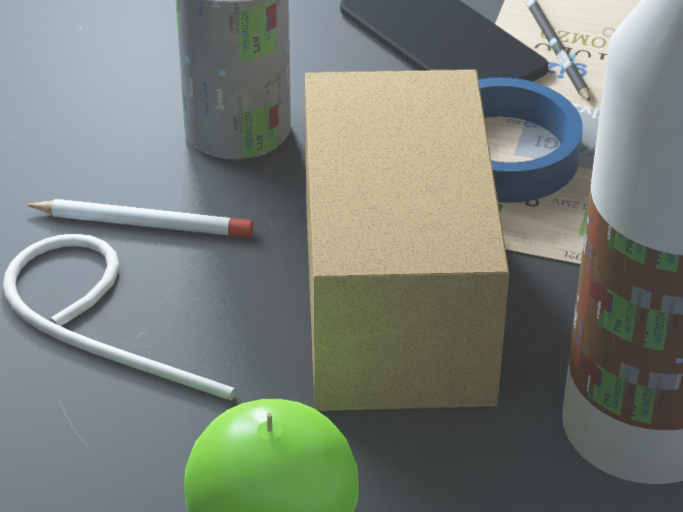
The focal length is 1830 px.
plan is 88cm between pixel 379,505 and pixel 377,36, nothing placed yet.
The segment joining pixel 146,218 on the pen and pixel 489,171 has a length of 22cm.
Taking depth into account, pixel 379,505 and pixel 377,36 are 40.2cm apart.
